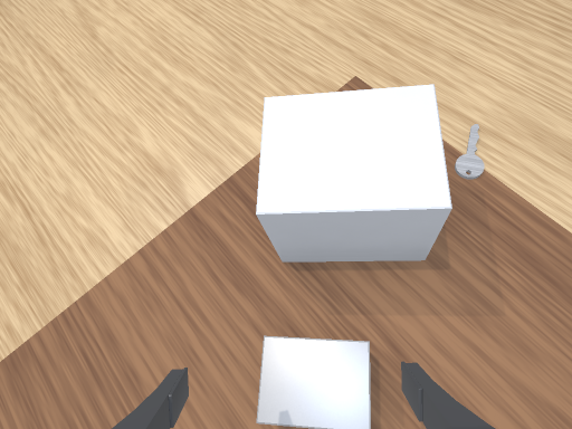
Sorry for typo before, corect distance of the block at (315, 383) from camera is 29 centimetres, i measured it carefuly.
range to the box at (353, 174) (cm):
29.1
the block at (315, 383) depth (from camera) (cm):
29
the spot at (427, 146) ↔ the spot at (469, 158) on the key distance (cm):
14.5
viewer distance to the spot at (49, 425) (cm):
37
